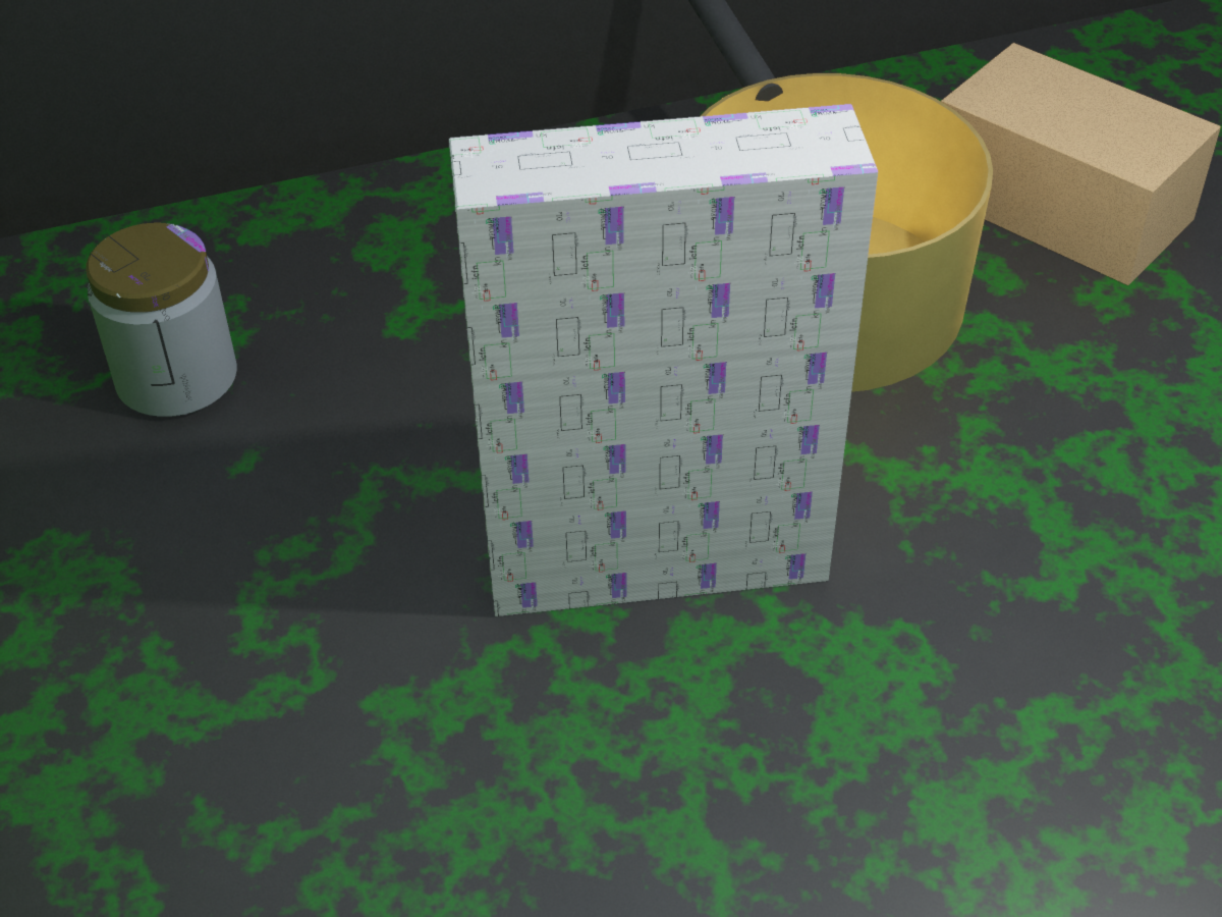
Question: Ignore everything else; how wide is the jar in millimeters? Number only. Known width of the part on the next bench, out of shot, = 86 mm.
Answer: 78

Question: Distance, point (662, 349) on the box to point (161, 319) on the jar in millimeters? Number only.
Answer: 357

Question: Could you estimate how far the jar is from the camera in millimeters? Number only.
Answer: 1056

